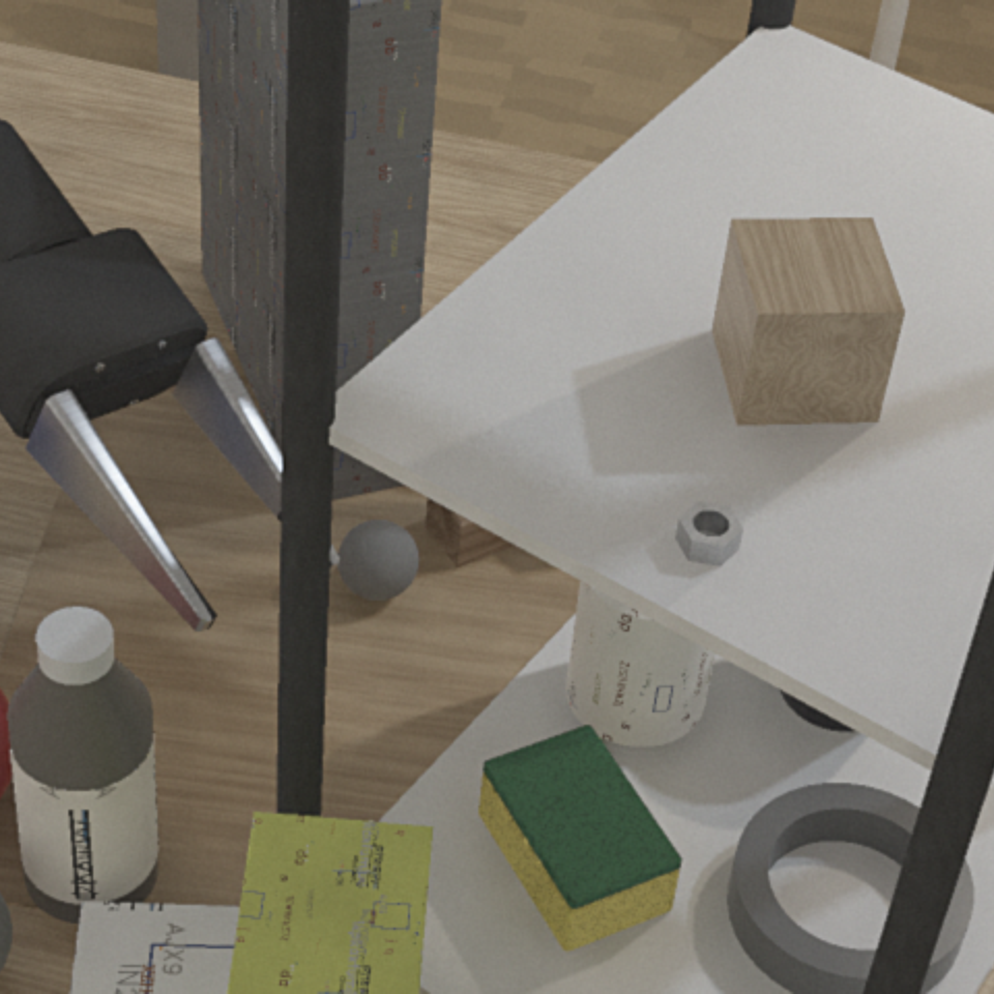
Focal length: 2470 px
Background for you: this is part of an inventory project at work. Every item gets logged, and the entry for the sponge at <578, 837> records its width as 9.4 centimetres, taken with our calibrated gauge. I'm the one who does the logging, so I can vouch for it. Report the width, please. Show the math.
Real span ≈ 9.4 cm (your figure)
No estimate is needed, so the answer is 9.4 cm.
